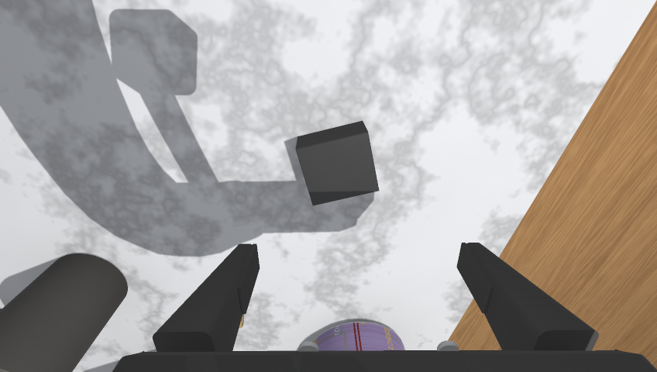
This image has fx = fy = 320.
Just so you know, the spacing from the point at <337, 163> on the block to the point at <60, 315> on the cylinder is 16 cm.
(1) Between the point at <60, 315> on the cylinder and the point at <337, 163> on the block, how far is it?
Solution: 16 cm
